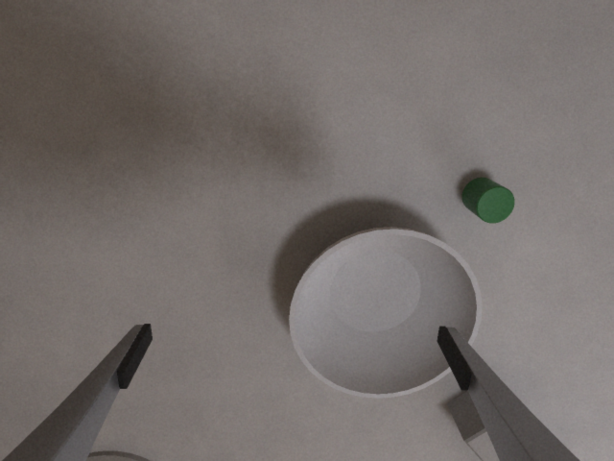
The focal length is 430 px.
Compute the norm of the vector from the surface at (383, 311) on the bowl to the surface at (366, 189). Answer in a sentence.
That's roughly 0.079 metres.

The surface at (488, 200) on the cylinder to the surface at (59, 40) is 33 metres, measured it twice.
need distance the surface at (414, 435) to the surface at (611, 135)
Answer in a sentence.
That's roughly 0.233 metres.

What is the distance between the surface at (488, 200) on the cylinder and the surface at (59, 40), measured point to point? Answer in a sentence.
33 metres can't be right. It looks like about 0.236 metres.

